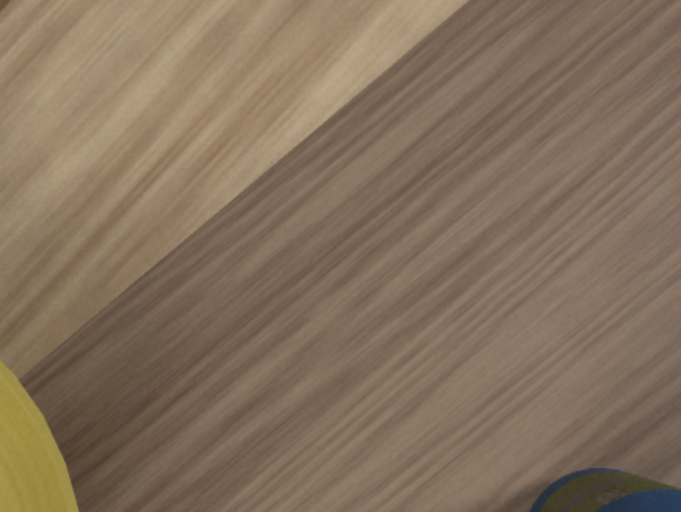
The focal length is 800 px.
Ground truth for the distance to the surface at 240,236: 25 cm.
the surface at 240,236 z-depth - 25 cm
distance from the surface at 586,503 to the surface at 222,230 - 13 cm
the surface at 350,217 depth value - 25 cm
